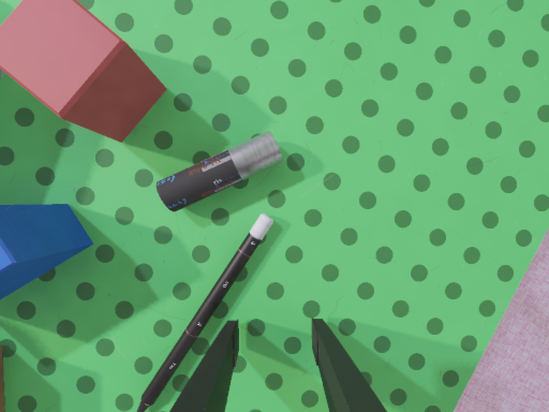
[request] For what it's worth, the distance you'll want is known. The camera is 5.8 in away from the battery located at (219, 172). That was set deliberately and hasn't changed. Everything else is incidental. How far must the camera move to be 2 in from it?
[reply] 3.8 in
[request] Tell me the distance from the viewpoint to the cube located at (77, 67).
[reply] about 4.5 in
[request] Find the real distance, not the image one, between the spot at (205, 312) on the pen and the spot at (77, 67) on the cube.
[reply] about 6.4 in
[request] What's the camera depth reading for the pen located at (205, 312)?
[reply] about 6.4 in
